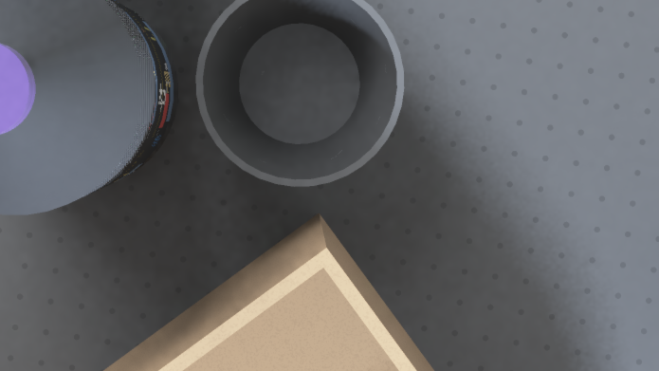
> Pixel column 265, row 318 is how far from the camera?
about 37 inches
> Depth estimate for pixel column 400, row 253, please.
about 37 inches
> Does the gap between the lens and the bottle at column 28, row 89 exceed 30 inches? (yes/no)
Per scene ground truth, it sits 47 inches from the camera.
yes
